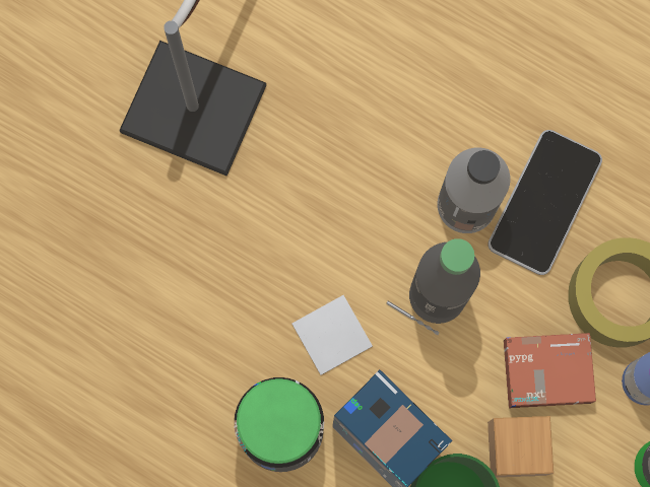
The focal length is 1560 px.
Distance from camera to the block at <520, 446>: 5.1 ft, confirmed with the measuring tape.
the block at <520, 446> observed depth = 5.1 ft.
